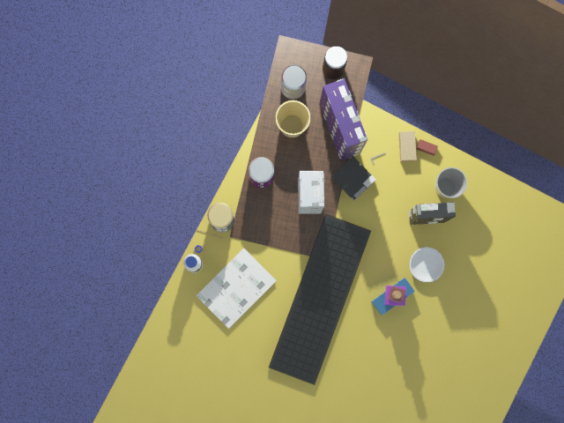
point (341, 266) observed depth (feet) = 9.1
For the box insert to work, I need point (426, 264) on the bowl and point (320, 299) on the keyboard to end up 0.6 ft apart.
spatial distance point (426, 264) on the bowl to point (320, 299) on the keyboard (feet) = 1
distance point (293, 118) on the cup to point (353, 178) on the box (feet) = 0.8
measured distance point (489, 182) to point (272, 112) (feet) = 2
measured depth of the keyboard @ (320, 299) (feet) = 9.1
